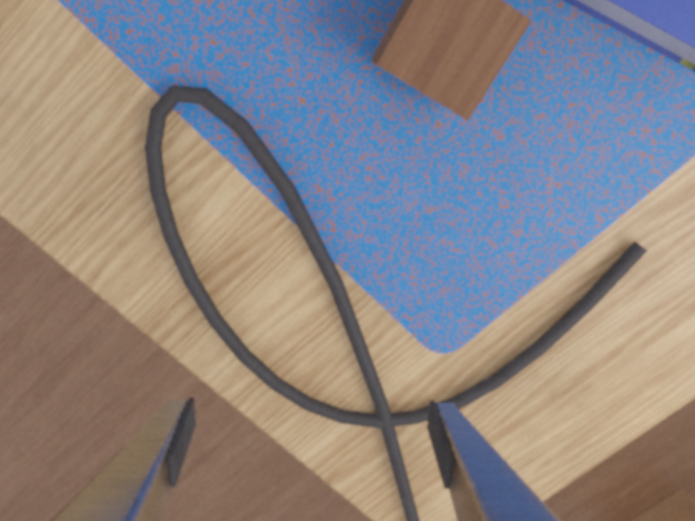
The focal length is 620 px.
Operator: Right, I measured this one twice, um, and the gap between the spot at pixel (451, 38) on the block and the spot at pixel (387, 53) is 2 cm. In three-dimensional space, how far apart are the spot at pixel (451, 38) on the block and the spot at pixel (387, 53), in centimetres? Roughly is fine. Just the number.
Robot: 2
